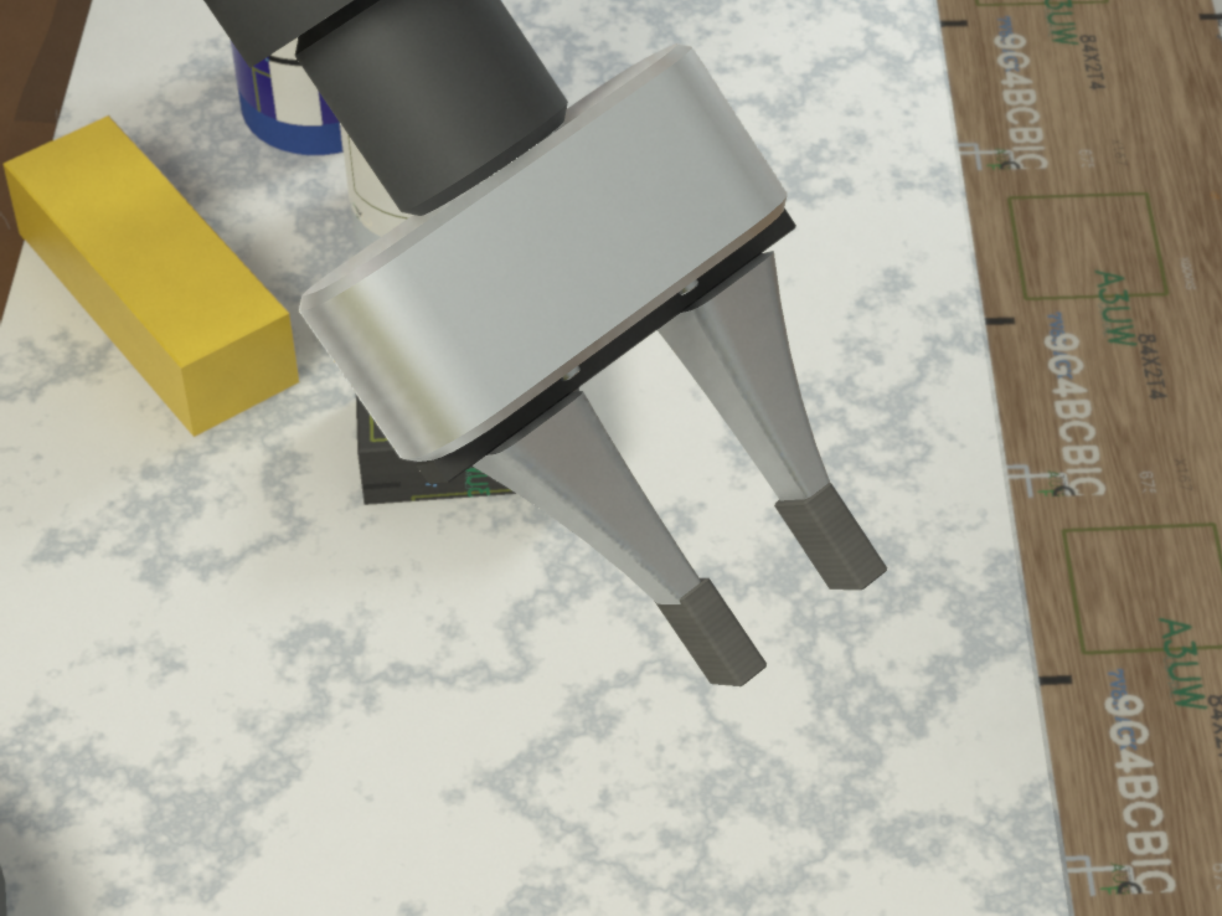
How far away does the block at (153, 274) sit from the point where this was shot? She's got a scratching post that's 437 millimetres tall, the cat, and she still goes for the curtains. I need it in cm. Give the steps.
Actual size: about 5.0 cm
Edge pixels: (95, 320), (207, 224)
Size in pixels = sqrt((207 - 95)^2 + (320 - 224)^2) = 148 px
Focal length: about 3090 px
Distance = focal length * actual size / size in pixels = 3090 * 5.0 / 148 = 104.4 cm
